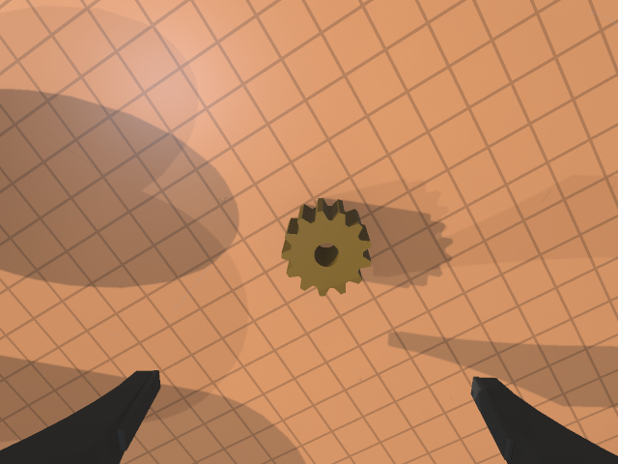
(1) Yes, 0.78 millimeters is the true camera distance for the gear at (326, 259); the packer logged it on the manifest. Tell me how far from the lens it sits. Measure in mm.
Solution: 0.78 millimeters can't be right. It looks like about 124 millimeters.
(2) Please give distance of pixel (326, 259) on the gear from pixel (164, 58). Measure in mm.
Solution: 70 millimeters
